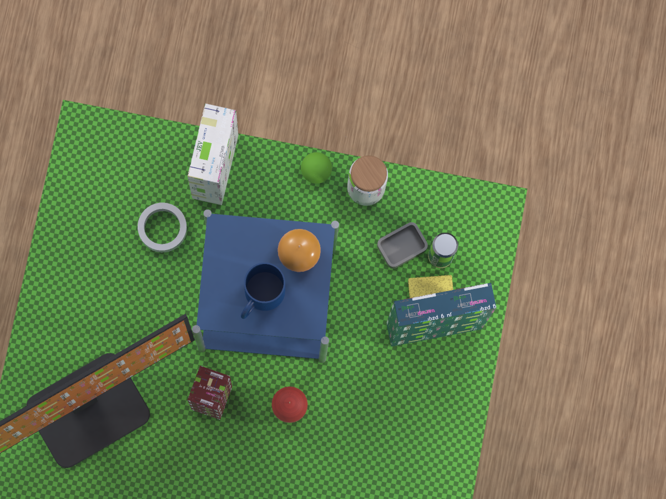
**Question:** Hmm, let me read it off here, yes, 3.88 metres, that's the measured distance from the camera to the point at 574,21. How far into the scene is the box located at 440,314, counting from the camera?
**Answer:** Approx. 2.98 metres

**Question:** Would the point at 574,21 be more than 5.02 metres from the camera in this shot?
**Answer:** No

